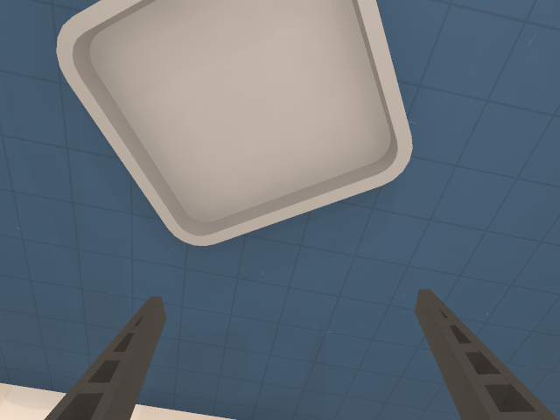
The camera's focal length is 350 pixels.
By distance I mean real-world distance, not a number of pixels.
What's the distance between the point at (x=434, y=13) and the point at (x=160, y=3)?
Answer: ~142 millimeters.
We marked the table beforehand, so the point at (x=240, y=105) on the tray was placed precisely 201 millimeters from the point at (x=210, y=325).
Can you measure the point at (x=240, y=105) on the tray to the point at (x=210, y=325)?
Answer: 201 millimeters.
